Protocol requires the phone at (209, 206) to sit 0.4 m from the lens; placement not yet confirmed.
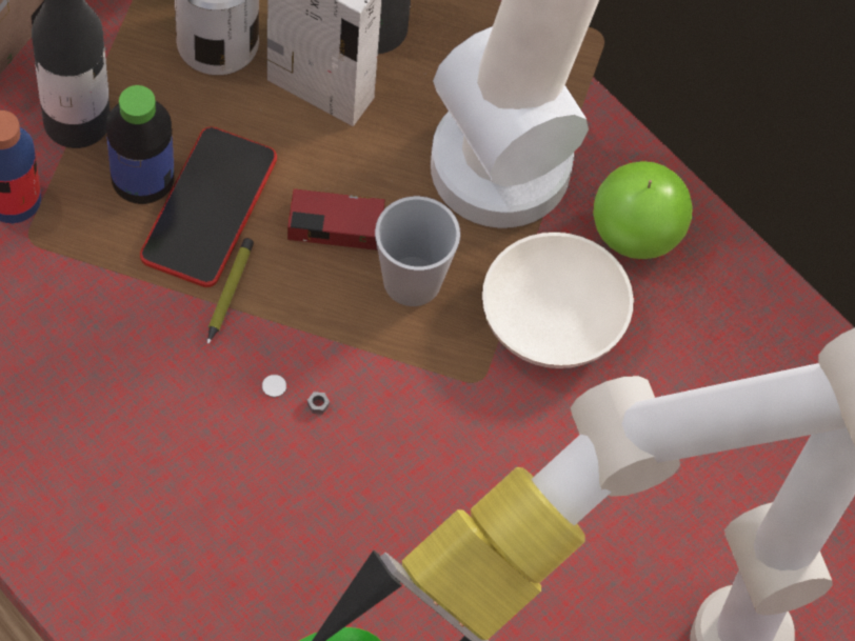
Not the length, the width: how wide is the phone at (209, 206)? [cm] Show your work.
Distance from the camera ≈ 230.7 cm
Edge pixels: (172, 188), (244, 224)
Span in pixels = sqrt((244 - 172)^2 + (224 - 188)^2) = 80 px
Focal length ≈ 2660 px
Real span = distance from the camera * span in pixels / focal length = 230.7 * 80 / 2660 = 6.9 cm
